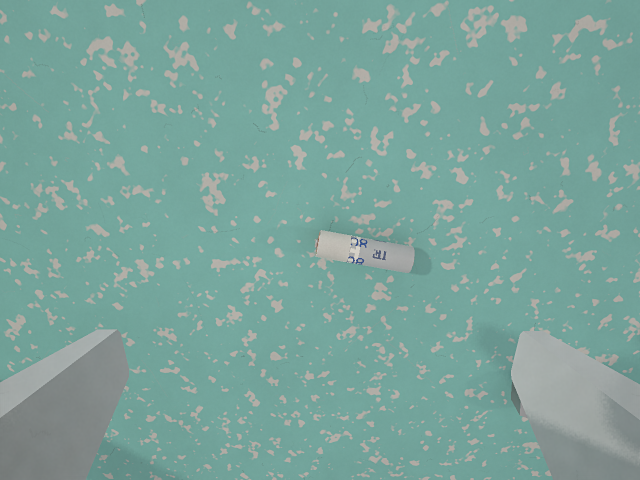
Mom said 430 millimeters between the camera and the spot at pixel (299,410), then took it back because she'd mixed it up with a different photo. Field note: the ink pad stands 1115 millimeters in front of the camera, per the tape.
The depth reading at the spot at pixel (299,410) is 265 millimeters.
